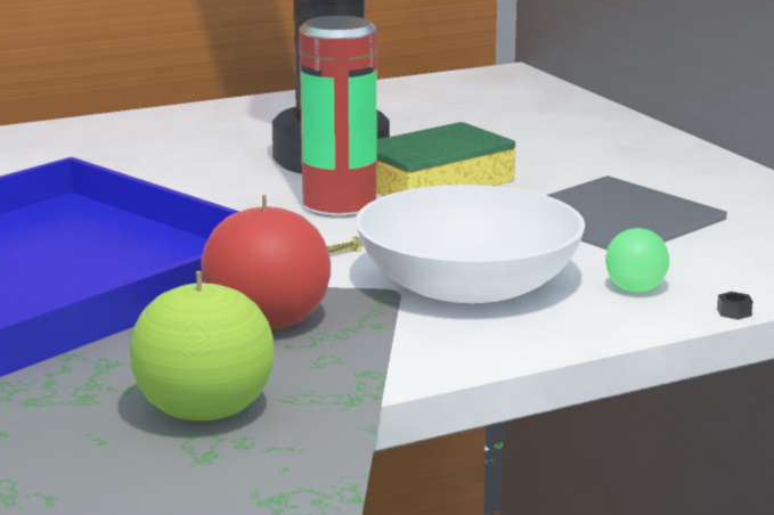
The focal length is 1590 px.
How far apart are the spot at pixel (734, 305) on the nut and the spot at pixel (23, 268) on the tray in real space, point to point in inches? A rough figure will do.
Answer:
18in
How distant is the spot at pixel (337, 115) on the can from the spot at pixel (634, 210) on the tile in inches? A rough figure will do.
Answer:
9in
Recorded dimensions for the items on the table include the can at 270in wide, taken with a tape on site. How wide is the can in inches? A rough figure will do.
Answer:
270in can't be right. It looks like about 2in.
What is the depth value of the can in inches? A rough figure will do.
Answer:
43in
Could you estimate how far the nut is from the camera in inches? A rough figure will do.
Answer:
38in
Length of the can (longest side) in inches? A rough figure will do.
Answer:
5in
